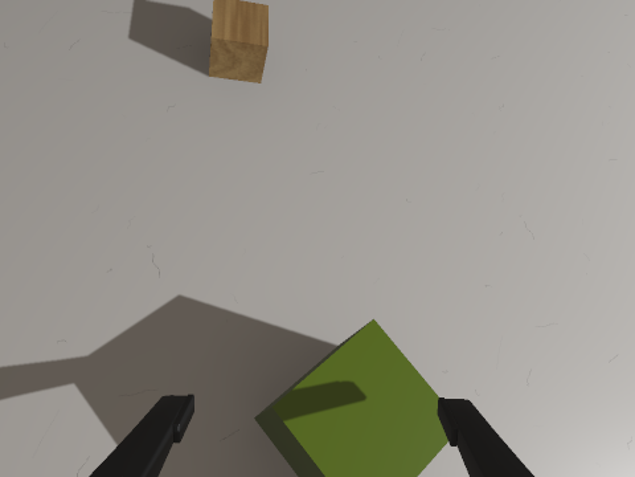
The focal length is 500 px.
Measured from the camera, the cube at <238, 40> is 21.7 cm away.
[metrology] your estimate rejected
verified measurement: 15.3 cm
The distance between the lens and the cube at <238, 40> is 15.3 cm.
